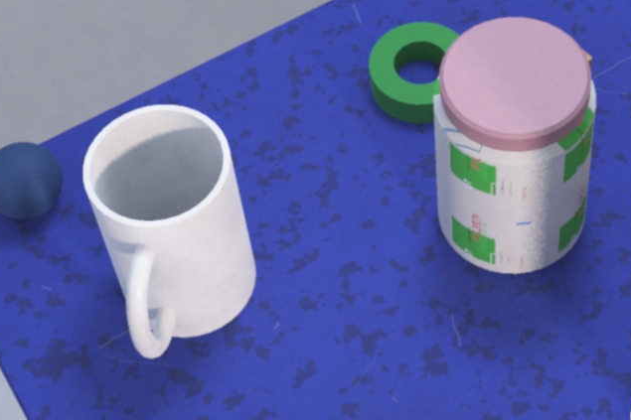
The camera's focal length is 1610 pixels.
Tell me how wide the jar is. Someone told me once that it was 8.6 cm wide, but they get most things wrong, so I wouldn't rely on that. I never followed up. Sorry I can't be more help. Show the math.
Distance from the camera ~ 81.3 cm
Edges: (435, 144), (591, 144)
Span in pixels = 591 - 435 = 156 px
True span = distance from the camera * span in pixels / focal length = 81.3 * 156 / 1610 = 7.9 cm
